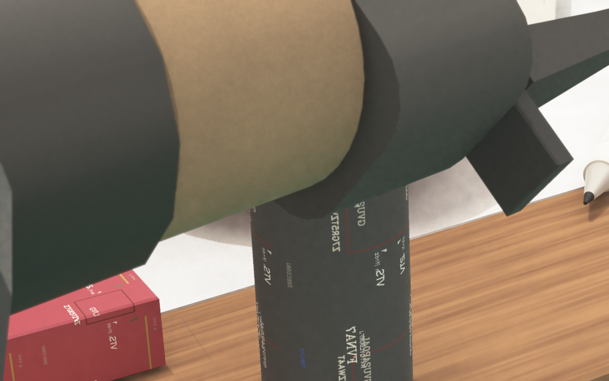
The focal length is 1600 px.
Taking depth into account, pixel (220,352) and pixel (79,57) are 0.328m apart.
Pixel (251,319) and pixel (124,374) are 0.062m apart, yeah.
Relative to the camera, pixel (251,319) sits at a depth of 0.624m.
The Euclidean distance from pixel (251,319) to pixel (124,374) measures 0.062m.
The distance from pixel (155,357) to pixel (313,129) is 0.277m.
